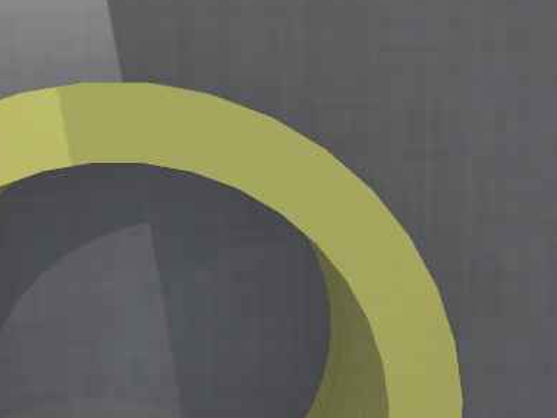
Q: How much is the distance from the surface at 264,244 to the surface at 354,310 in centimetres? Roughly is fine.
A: 4 centimetres
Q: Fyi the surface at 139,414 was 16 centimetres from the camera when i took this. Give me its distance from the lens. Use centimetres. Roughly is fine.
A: 16 centimetres
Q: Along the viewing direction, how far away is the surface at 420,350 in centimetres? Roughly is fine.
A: 11 centimetres
